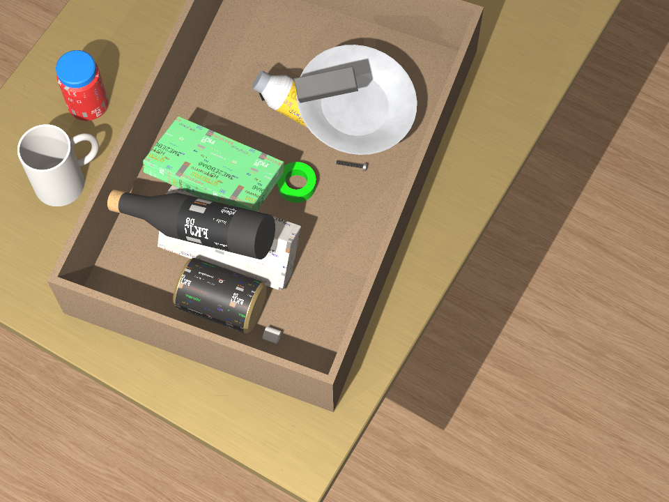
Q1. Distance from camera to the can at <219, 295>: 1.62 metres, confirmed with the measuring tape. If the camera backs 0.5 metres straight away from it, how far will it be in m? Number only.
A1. 2.12

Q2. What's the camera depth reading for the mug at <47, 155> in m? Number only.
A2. 1.74

